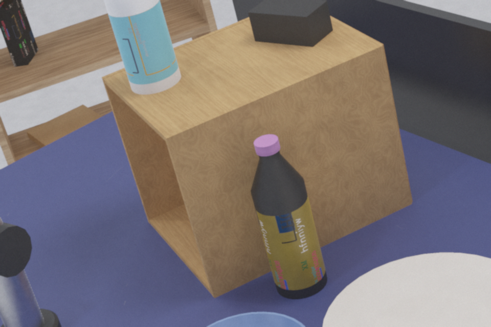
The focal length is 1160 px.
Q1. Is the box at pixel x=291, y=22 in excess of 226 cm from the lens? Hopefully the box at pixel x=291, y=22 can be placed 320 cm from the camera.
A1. no

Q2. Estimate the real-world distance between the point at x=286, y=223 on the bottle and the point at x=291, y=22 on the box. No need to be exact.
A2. 28 cm

